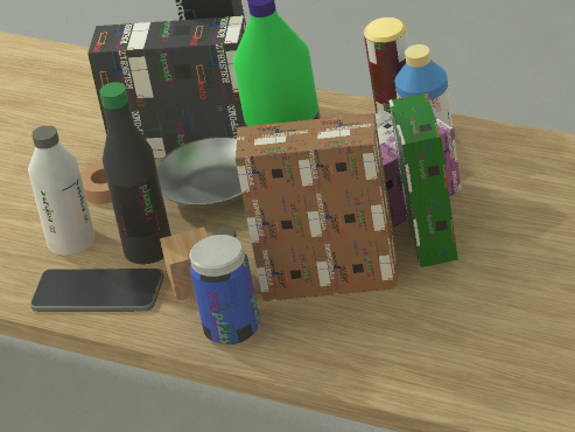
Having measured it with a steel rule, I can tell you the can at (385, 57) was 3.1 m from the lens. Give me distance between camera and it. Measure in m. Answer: The z-distance from the camera to the can at (385, 57) is 3.1 m.
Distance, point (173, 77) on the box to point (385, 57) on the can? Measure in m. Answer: Going straight from point (173, 77) on the box to point (385, 57) on the can covers 0.26 m.
